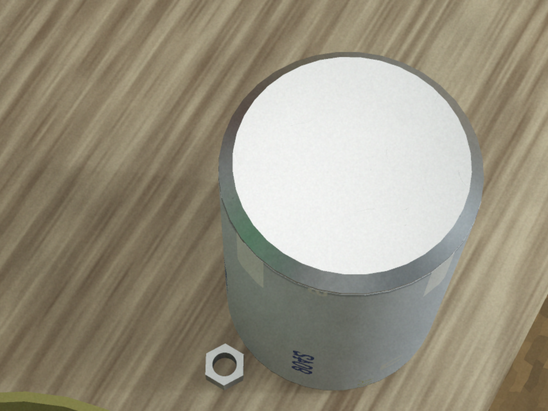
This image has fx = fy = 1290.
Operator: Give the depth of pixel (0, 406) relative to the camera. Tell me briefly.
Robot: 38 centimetres, roughly.
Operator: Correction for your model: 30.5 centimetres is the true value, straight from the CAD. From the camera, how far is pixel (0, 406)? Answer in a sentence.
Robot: The answer is 30.5 centimetres.
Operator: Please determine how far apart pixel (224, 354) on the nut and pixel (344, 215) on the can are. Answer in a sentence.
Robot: I get 8.9 centimetres.
